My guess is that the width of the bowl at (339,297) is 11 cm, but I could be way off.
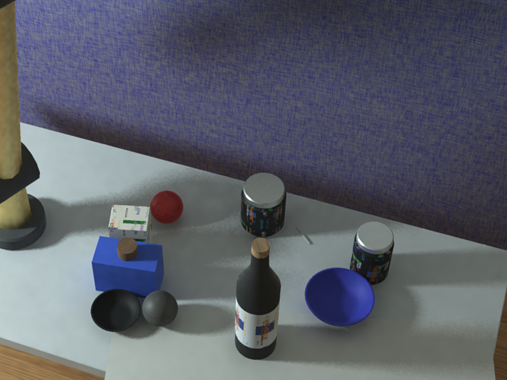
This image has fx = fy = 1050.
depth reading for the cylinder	194 cm
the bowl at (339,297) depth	199 cm
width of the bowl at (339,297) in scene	13 cm
